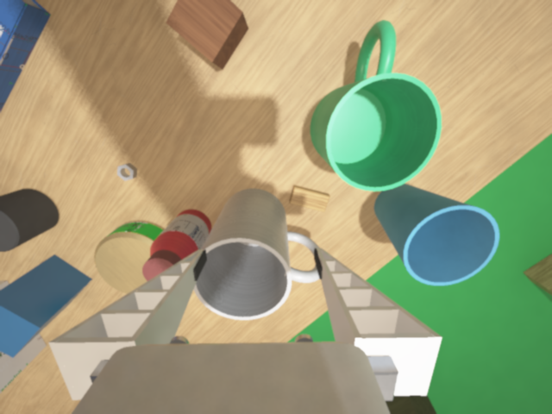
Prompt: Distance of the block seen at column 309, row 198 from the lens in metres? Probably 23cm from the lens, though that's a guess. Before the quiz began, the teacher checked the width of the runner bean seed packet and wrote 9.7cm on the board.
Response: 0.268 meters

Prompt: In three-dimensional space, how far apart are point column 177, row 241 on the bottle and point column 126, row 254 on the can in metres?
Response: 0.087 meters

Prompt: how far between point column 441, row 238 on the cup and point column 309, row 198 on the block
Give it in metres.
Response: 0.134 meters

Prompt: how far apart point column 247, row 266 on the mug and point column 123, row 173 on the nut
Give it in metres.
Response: 0.166 meters

